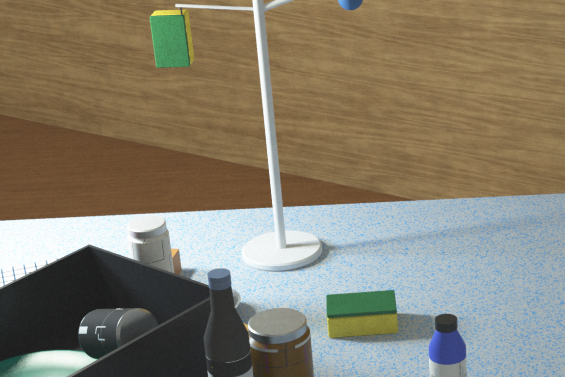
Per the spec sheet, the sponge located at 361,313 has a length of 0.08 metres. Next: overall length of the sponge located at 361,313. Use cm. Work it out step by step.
Real span = 8.0 cm (as stated)
No estimate is needed, so the answer is 8.0 cm.
